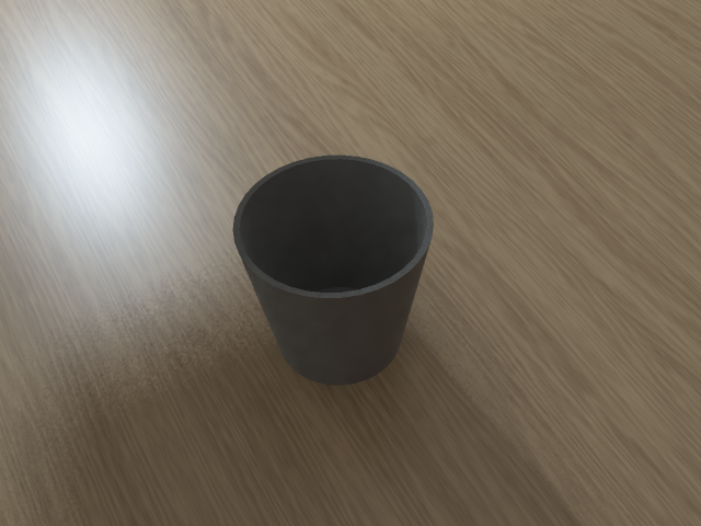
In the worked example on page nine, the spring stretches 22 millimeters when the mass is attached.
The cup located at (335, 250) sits 500 millimeters from the camera.
